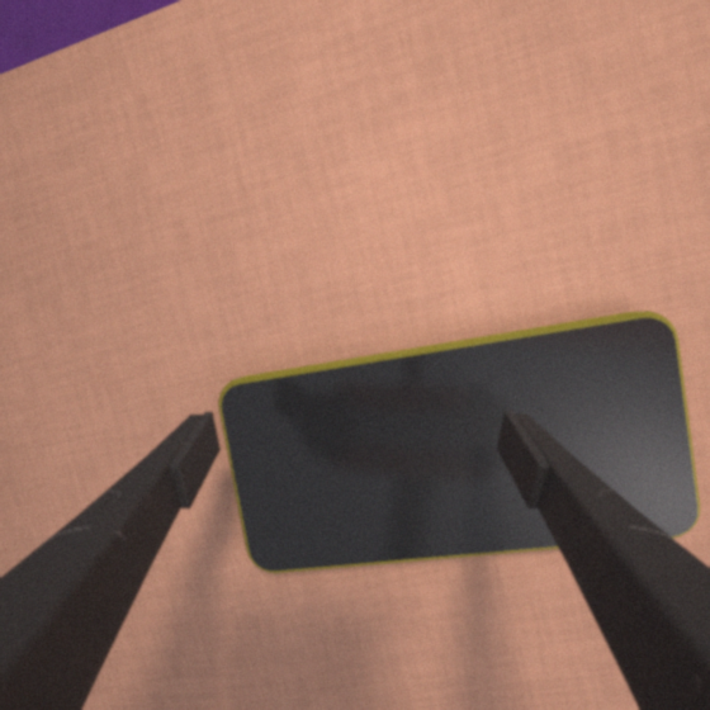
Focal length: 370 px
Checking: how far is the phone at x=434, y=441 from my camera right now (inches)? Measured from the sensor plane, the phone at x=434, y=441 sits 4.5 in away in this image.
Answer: 4.5
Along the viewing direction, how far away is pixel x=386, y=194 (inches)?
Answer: 4.7
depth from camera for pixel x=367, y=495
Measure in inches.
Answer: 4.7
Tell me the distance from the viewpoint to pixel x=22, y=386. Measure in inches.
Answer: 5.6
